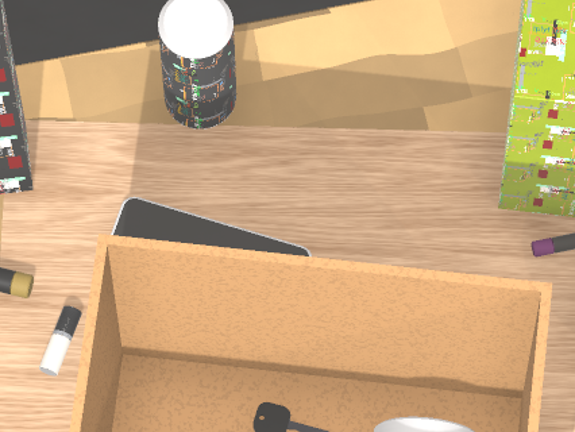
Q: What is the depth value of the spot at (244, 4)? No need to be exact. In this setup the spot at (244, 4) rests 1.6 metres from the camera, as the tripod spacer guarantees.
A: Depth: 1.6 metres.
